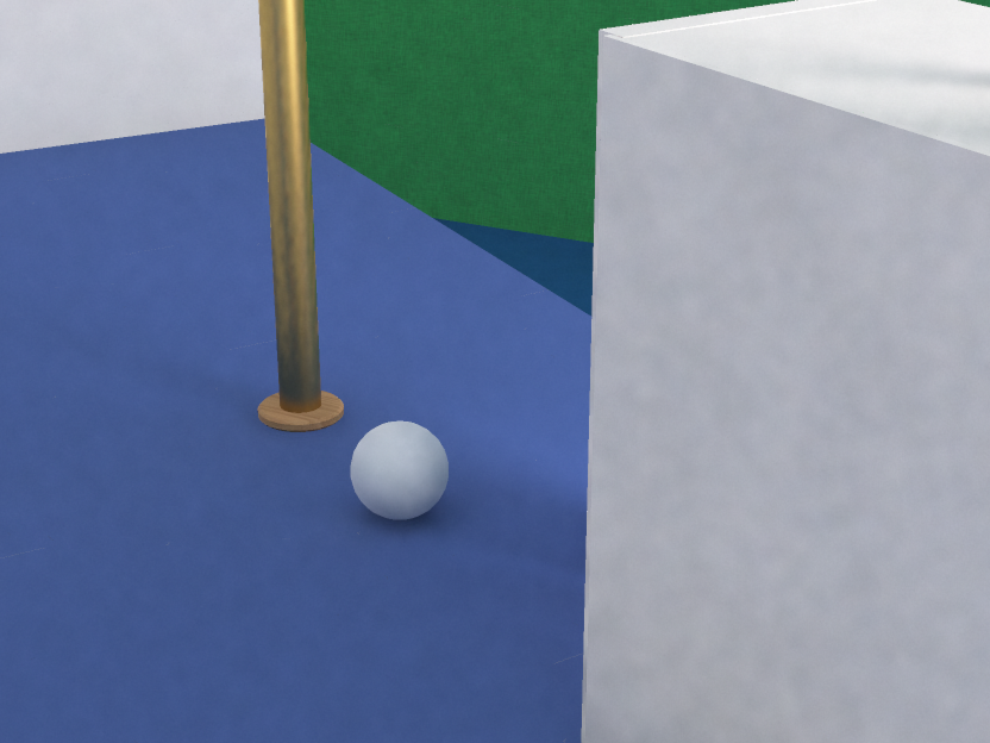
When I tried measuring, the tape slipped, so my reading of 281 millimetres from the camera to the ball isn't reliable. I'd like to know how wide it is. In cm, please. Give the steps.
Depth ~ 104.4 cm
Endpoints: (350, 470), (447, 470)
Span in the image = 447 - 350 = 97 px
Focal length ~ 1840 px
Actual span = depth * span in the image / focal length = 104.4 * 97 / 1840 = 5.5 cm
